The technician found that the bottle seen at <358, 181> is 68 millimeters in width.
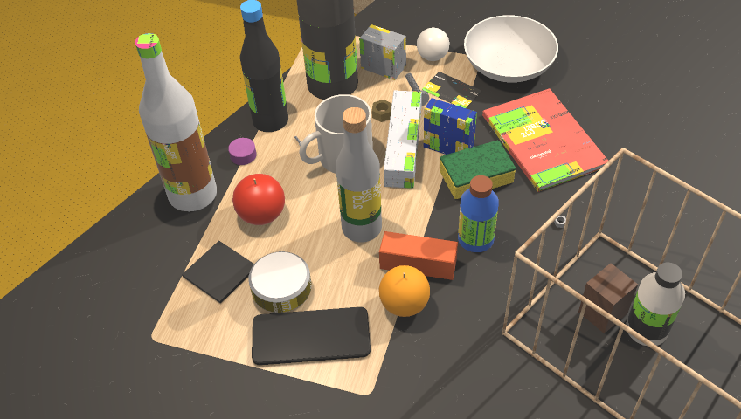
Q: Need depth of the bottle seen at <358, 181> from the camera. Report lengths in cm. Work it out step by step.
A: Physical span = 6.8 cm (your figure)
Opposite edges: (336, 176), (379, 172)
Span in the image = sqrt((379 - 336)**2 + (176 - 172)**2) = 43 px
Focal length ~ 870 px
Distance = focal length * physical span / span in the image = 870 * 6.8 / 43 = 137.6 cm
